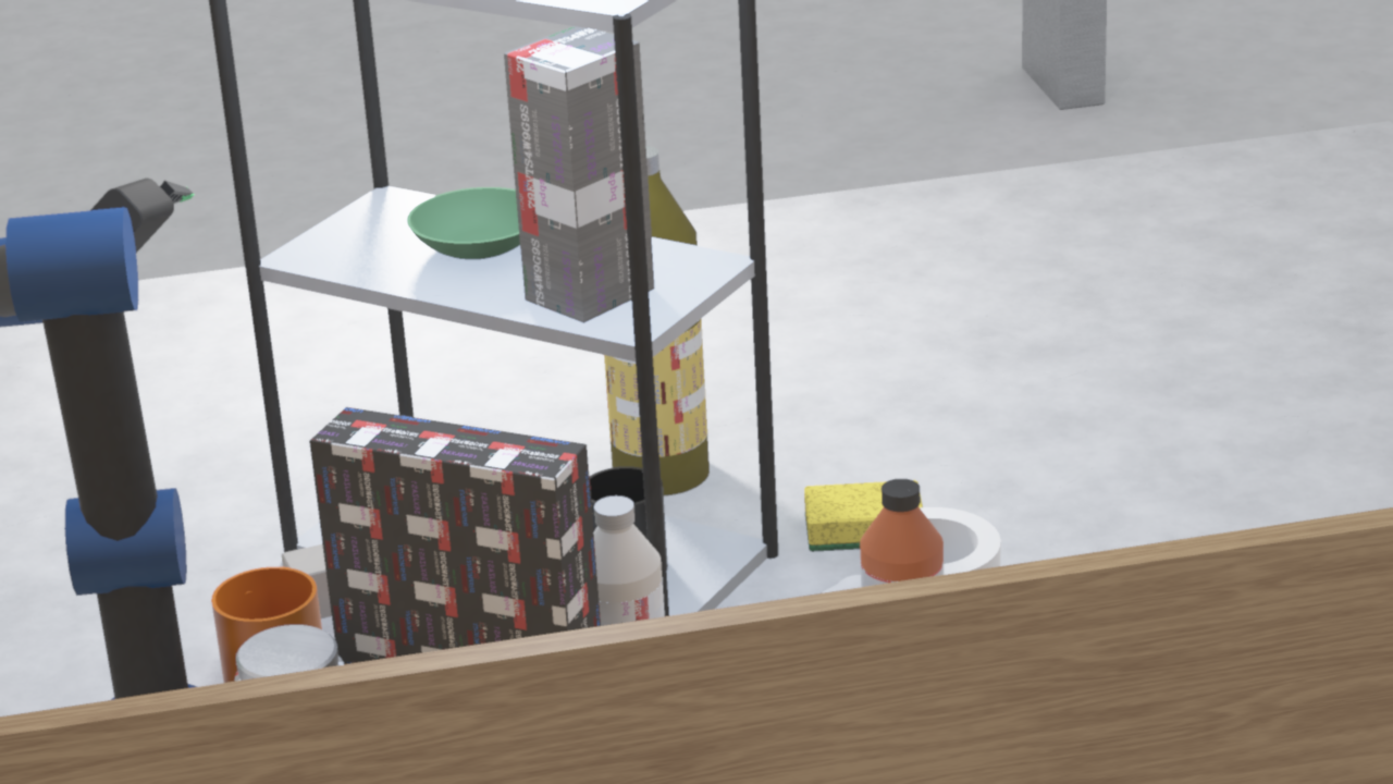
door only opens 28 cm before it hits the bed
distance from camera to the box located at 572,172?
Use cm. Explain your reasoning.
True span ≈ 22.1 cm
Edge pixels: (557, 33), (578, 321)
Apparent span = √((578 − 557)² + (321 − 33)²) = 289 px
Focal length ≈ 2780 px
Depth = focal length × true span / apparent span = 2780 × 22.1 / 289 = 212.6 cm
